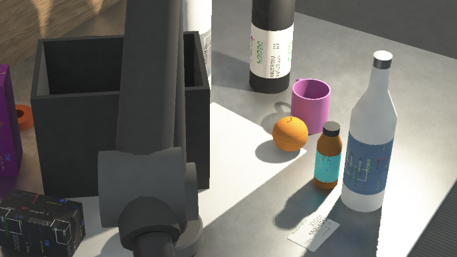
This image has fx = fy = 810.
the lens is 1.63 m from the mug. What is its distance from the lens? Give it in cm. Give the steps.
Distance from the camera ~ 163.0 cm (as stated)
Answer: 163.0 cm
